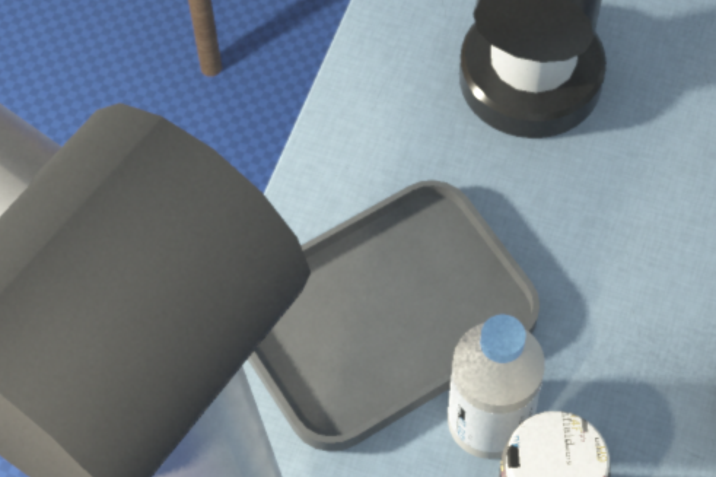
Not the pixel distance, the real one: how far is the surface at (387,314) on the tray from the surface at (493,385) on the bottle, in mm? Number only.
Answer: 174
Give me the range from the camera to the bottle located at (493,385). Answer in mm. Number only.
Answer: 1081
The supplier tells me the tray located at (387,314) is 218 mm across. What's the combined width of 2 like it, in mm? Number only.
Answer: 436
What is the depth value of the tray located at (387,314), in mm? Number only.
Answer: 1234
